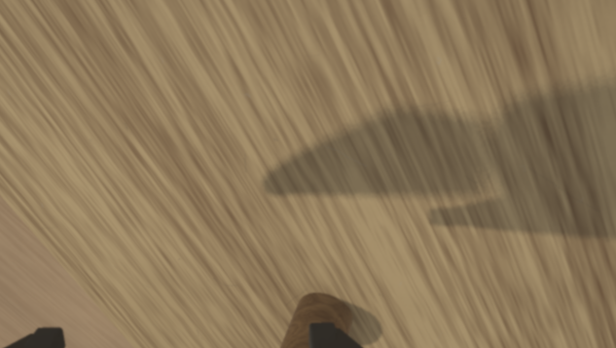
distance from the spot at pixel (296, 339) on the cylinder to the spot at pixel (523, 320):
0.091 m
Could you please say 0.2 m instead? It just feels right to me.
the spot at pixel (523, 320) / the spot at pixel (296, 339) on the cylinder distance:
0.091 m
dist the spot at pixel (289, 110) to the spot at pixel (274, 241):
0.064 m
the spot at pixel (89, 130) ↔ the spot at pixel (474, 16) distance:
0.157 m
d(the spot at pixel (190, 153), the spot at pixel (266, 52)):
0.057 m
